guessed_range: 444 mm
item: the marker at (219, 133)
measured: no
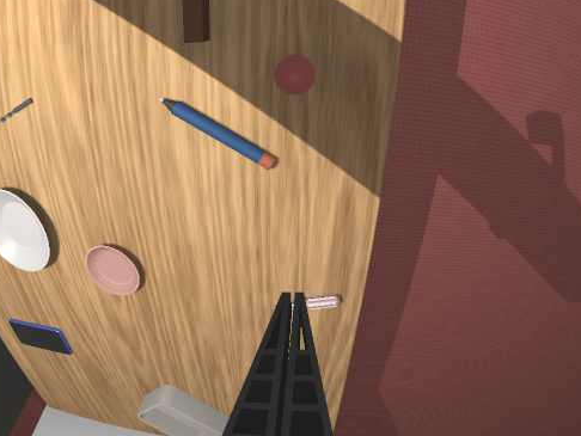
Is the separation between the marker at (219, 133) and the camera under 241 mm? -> no
